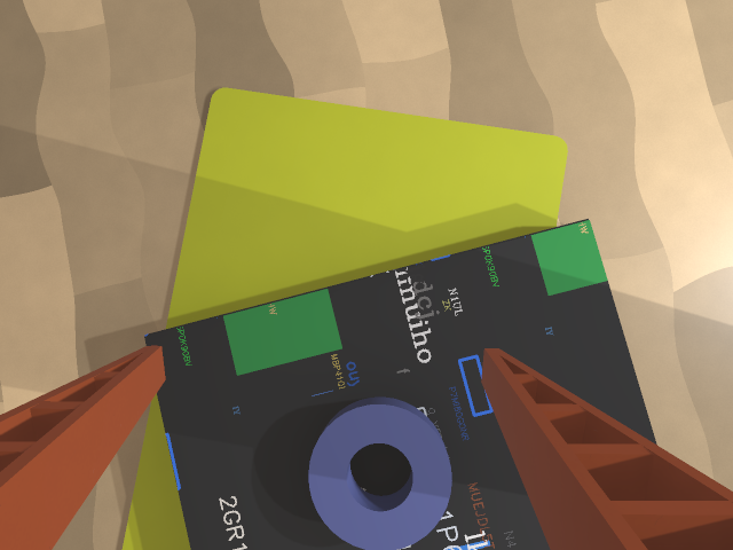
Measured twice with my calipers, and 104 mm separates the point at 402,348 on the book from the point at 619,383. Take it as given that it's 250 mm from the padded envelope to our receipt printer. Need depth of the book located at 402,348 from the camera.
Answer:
About 237 mm
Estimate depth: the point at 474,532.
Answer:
About 229 mm
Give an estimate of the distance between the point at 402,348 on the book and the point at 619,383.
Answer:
104 mm
